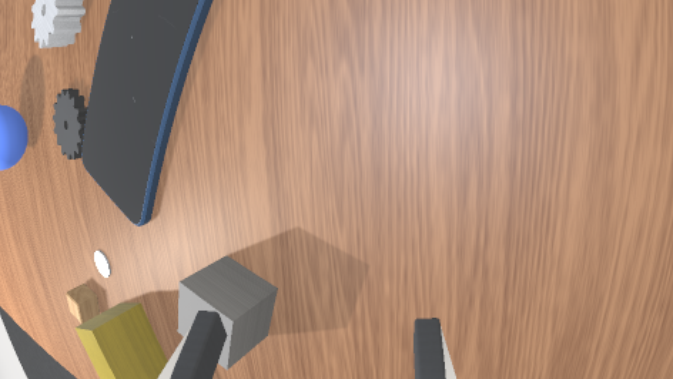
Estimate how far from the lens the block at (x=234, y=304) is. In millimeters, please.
179mm

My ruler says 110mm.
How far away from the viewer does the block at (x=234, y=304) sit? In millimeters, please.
110mm

